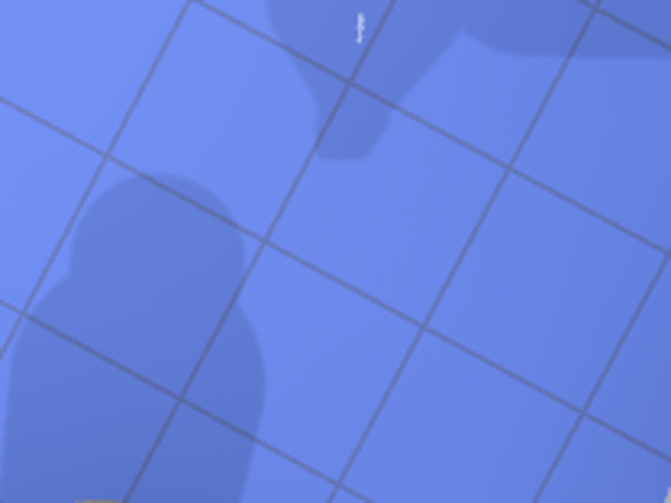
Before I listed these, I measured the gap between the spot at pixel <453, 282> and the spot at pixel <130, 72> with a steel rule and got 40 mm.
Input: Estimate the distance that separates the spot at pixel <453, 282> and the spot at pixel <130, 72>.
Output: 40 mm
